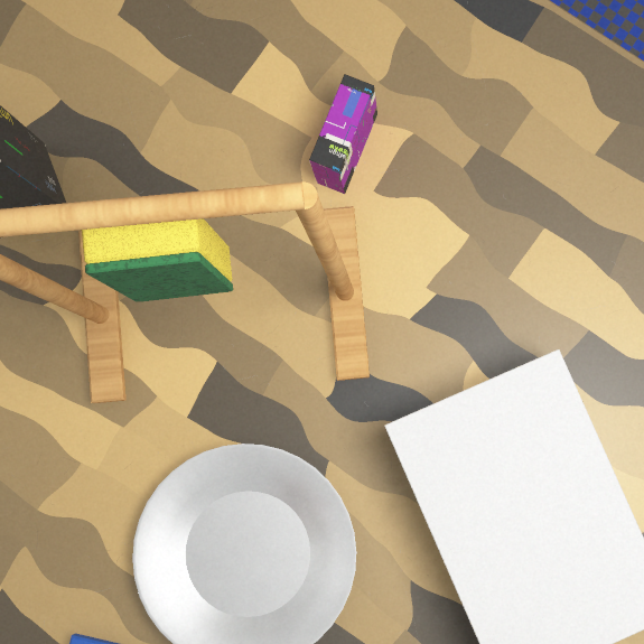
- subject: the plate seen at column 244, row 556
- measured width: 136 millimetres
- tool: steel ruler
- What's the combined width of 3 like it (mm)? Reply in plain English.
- It works out to 408 millimetres.
